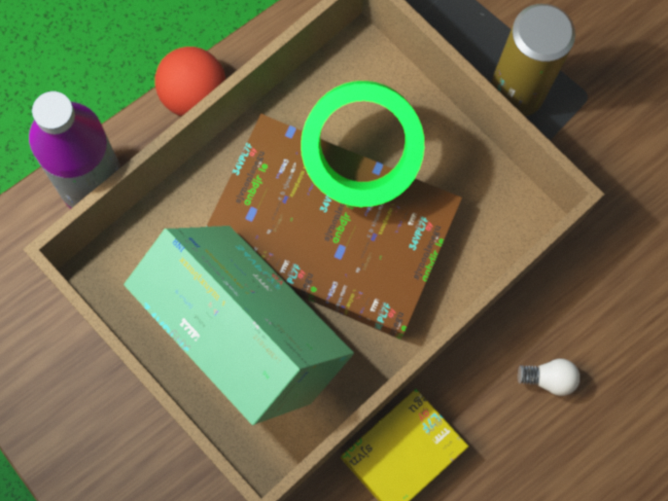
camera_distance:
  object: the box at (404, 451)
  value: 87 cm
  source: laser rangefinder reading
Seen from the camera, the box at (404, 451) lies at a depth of 87 cm.
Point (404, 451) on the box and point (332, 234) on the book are 17.7 cm apart.
